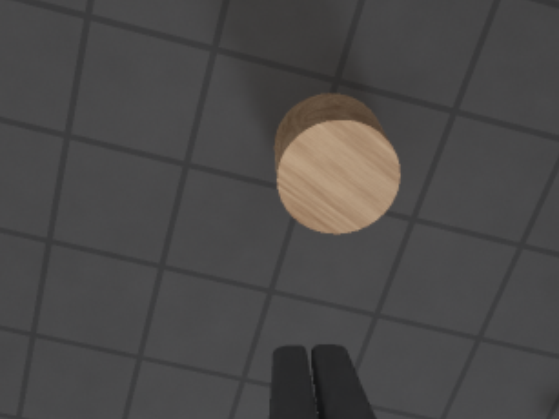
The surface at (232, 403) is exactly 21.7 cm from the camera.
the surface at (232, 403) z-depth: 21.7 cm
